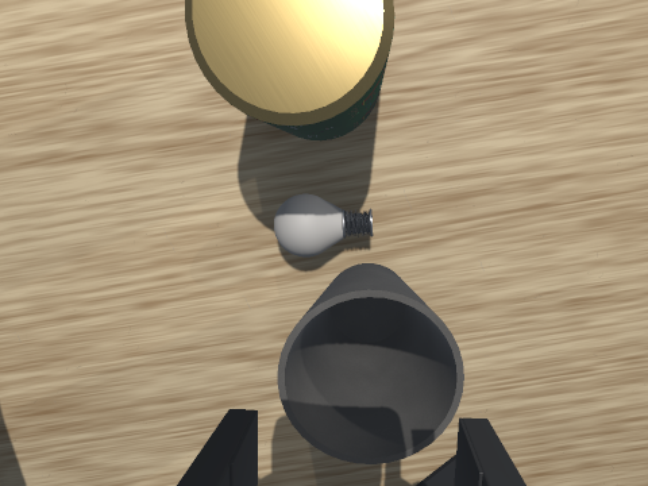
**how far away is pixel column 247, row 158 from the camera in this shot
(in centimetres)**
It's about 27.6 centimetres away.

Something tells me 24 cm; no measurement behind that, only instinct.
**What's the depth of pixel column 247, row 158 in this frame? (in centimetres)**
Approximately 27.6 centimetres.

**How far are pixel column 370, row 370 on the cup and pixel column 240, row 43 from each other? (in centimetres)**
Somewhere around 18 centimetres.

